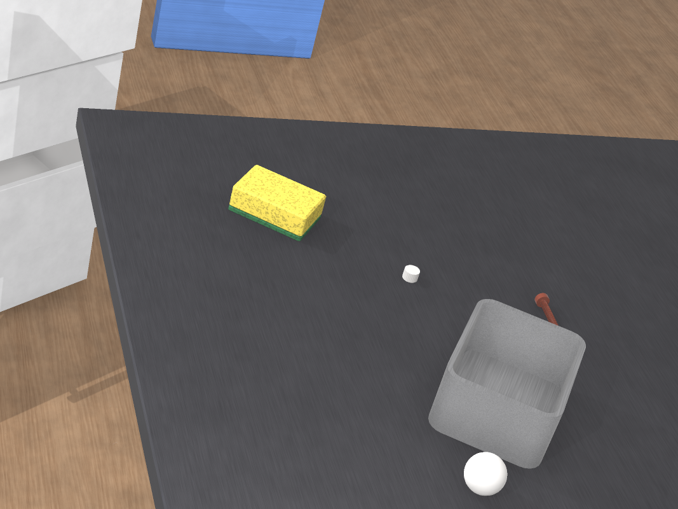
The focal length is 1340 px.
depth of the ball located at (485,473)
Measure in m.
1.22

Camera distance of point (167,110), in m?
3.03

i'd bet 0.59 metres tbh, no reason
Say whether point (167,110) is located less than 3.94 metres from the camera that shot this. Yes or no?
yes

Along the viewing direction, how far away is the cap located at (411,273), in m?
1.48

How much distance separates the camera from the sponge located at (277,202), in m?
1.49

